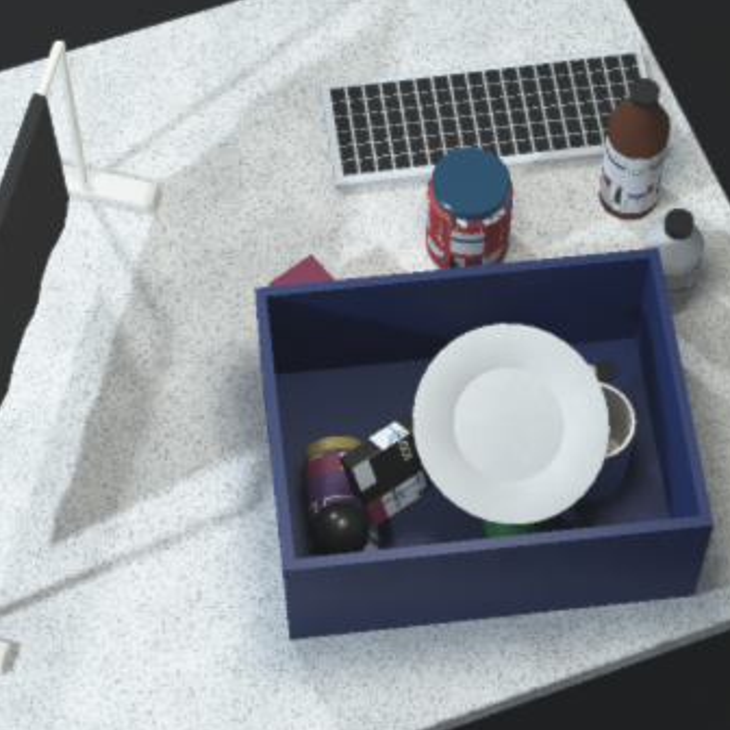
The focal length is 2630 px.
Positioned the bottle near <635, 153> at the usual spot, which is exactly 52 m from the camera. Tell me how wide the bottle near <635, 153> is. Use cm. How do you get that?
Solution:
52 m can't be right, so I'll go by the picture.
Depth ≈ 269.9 cm
Edge pixels: (607, 145), (665, 153)
Size in pixels = √((665 - 607)² + (153 - 145)²) = 59 px
Physical size = depth × size in pixels / focal length = 269.9 × 59 / 2630 = 6.1 cm
